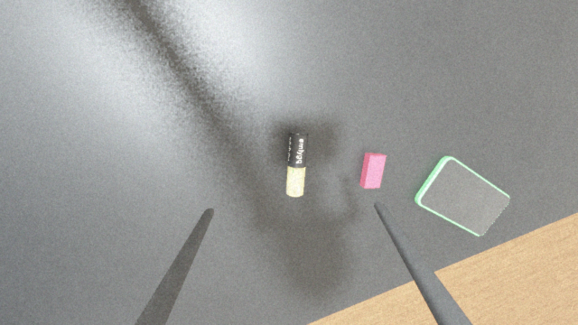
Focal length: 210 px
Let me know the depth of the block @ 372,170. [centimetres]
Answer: 23.2 centimetres.
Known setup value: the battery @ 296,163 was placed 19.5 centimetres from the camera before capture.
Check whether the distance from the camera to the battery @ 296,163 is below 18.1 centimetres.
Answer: Nope.
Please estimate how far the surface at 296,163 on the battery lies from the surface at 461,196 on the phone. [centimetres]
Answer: 22.5 centimetres.
